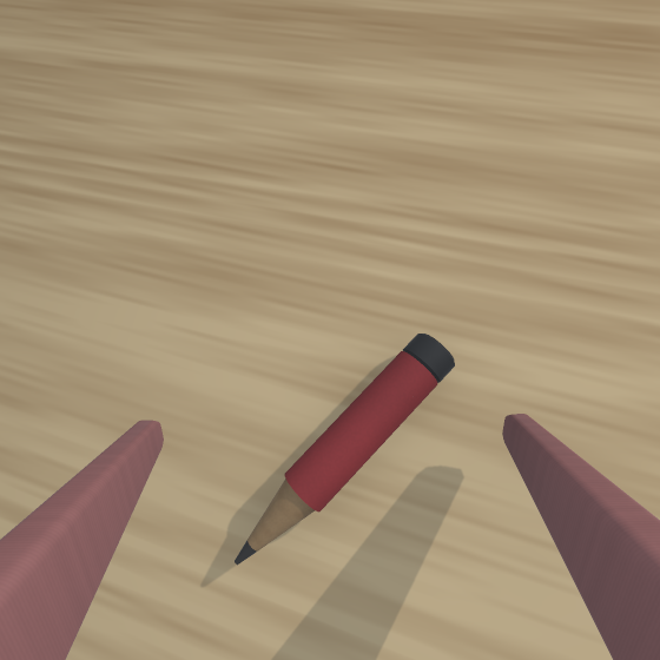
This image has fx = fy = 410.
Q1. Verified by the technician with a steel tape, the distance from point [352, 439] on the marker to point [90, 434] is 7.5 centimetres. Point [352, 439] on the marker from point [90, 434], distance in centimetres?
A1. 7.5 centimetres

